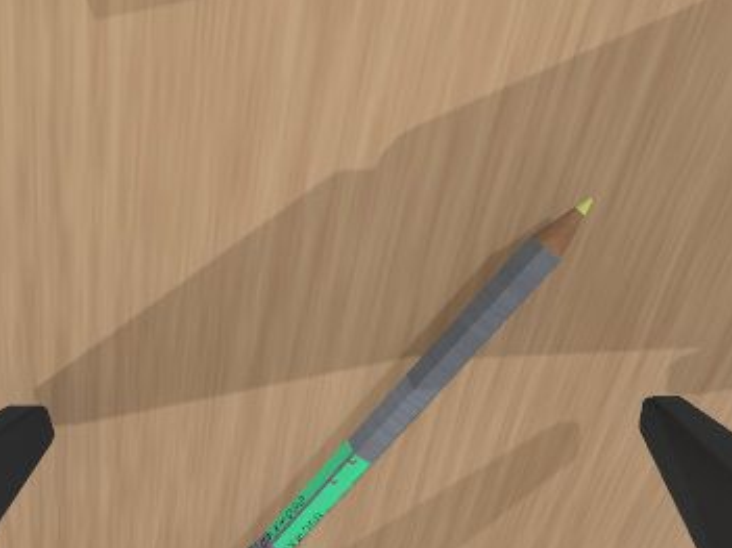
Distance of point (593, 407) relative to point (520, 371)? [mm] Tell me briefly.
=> The vector from point (520, 371) to point (593, 407) has a length of 17 mm.
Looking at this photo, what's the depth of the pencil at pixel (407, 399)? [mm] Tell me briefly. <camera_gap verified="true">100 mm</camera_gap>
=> The camera sees the pencil at pixel (407, 399) at a depth of 100 mm.
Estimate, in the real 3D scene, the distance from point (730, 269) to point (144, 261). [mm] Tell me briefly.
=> The 3D distance between point (730, 269) and point (144, 261) comes to 94 mm.
